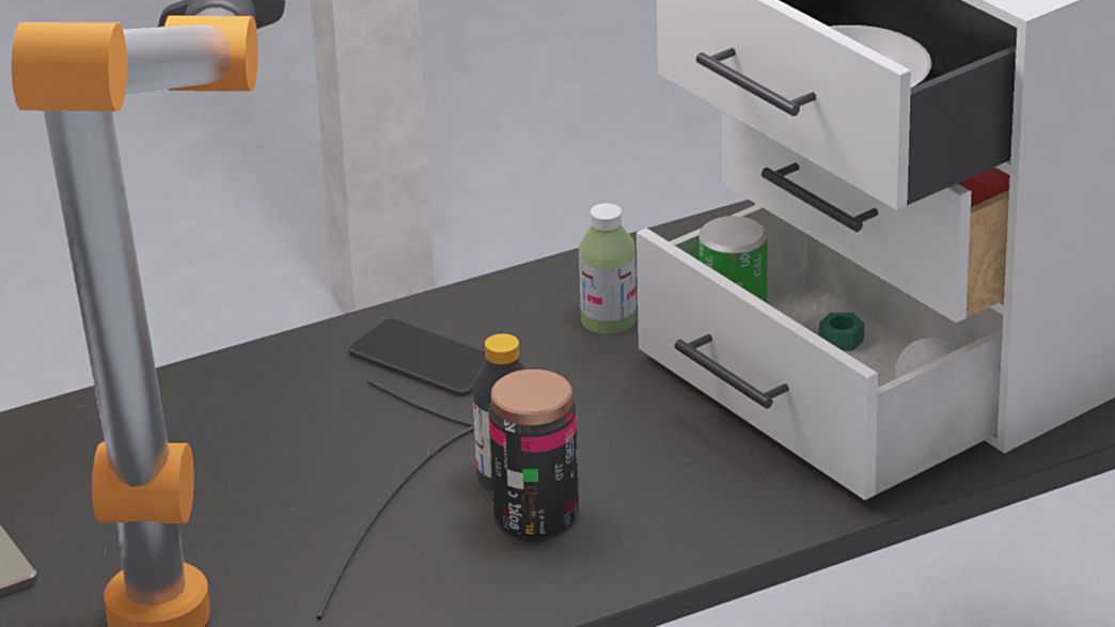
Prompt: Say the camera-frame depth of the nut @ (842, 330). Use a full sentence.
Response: The camera sees the nut @ (842, 330) at a depth of 10.1 ft.

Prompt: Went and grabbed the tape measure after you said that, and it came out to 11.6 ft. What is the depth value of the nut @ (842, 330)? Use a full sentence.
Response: The nut @ (842, 330) sits 11.6 ft from the camera.

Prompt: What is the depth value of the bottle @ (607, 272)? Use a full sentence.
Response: The range from the camera to the bottle @ (607, 272) is 11.7 ft.

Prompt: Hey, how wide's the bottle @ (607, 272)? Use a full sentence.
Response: The width across the bottle @ (607, 272) works out to 0.2 ft.

